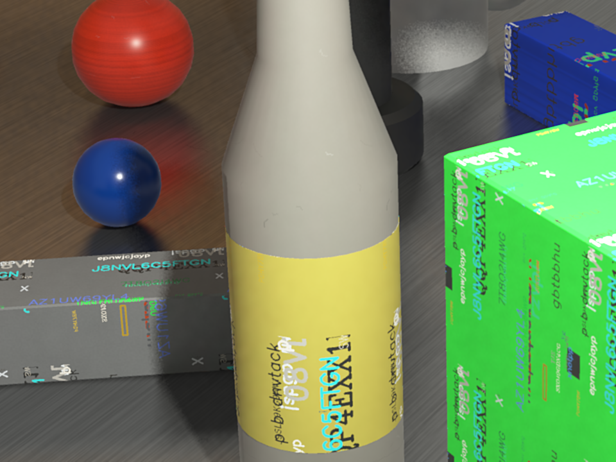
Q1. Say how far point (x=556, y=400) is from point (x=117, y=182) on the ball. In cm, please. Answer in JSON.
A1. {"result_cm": 49.1}

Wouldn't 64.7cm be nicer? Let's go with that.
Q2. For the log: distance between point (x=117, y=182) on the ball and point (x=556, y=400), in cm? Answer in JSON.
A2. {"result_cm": 49.1}

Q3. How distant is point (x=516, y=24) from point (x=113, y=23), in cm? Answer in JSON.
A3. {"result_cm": 21.8}

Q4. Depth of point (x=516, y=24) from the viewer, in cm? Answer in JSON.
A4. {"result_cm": 108}

